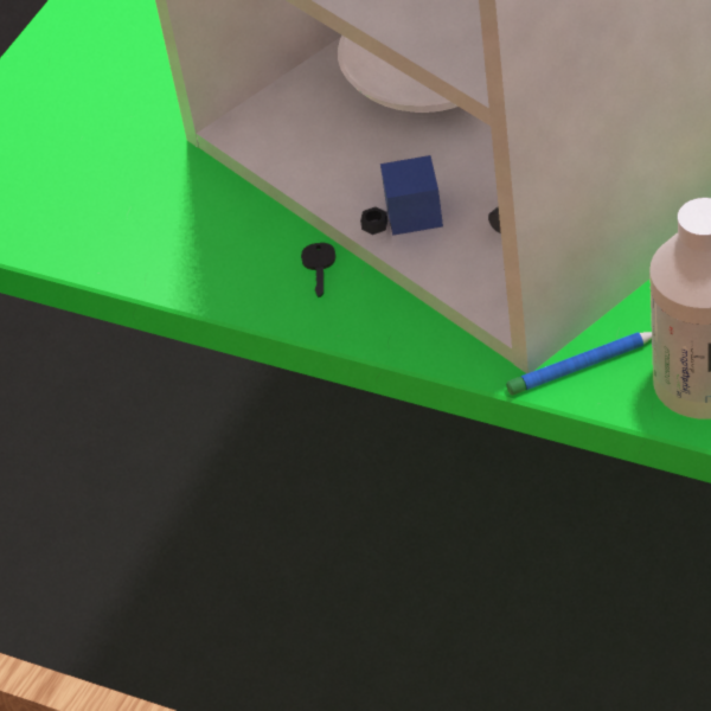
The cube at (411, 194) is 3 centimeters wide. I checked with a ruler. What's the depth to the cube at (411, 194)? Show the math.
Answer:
True size ≈ 3.0 cm (your figure)
Opposite edges: (385, 199), (437, 190)
Size in pixels = sqrt((437 - 385)^2 + (199 - 190)^2) = 53 px
Focal length ≈ 2280 px
Distance from the camera = focal length * true size / size in pixels = 2280 * 3.0 / 53 = 129.1 cm
